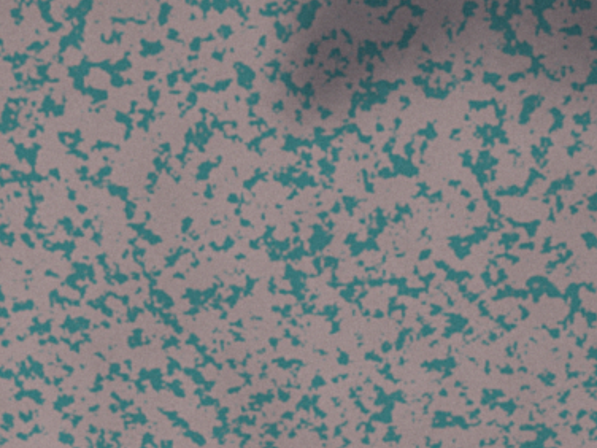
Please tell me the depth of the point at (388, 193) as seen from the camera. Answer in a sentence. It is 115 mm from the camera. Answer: In camera coordinates, the point at (388, 193) has a depth of 115 mm.
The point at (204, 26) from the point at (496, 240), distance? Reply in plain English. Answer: Straight-line distance, the point at (204, 26) to the point at (496, 240): 52 mm.
